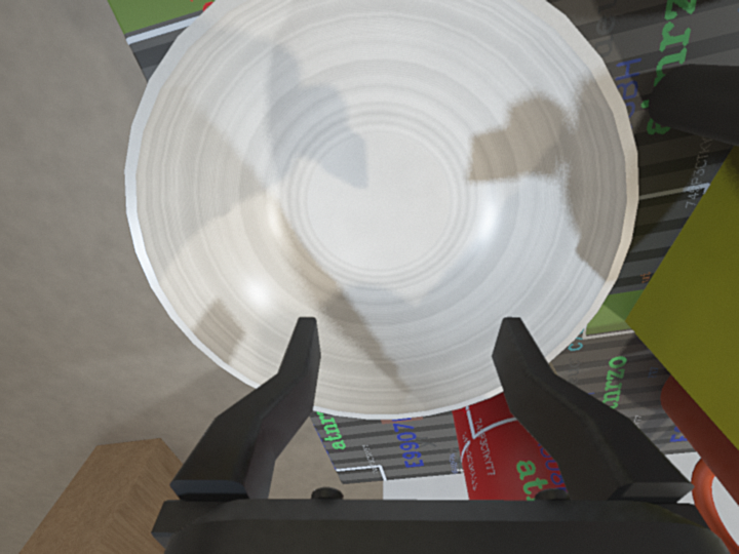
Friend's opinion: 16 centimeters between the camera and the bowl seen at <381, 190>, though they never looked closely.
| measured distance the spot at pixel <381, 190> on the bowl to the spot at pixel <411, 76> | 4.5 centimeters |
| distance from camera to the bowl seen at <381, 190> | 15.7 centimeters |
